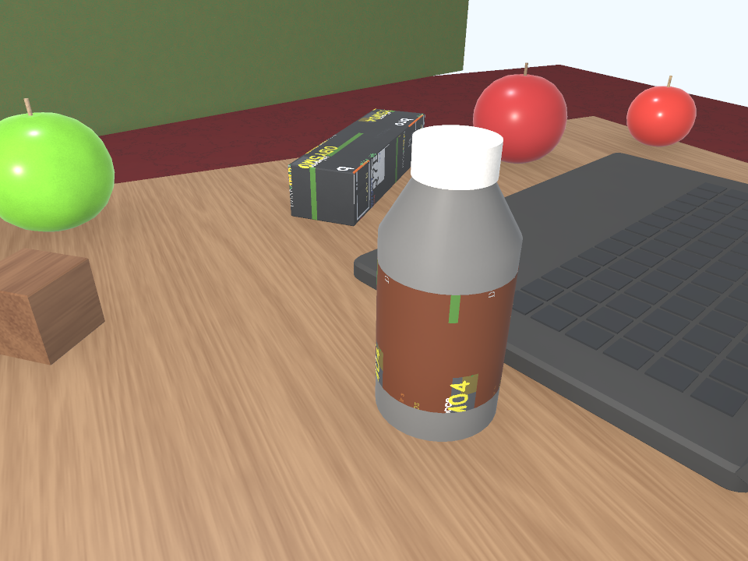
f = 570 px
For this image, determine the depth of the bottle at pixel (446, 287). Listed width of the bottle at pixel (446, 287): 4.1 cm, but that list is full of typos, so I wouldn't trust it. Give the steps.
Actual size: about 4.9 cm
Edges: (377, 280), (515, 285)
Apparent size = sqrt((515 - 377)^2 + (285 - 280)^2) = 138 px
Distance from the camera = focal length * actual size / apparent size = 570 * 4.9 / 138 = 20.2 cm
